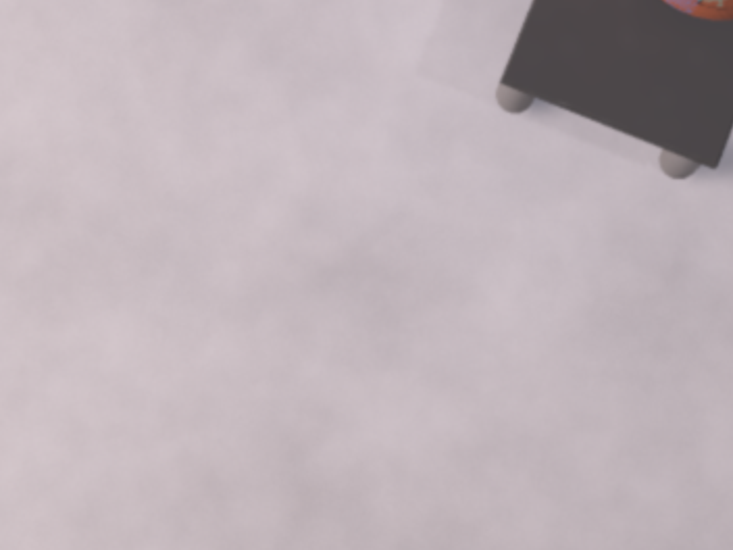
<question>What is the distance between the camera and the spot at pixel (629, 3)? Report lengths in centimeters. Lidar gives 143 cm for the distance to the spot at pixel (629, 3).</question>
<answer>143 cm</answer>
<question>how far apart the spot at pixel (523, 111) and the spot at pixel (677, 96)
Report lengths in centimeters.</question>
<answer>about 10 cm</answer>
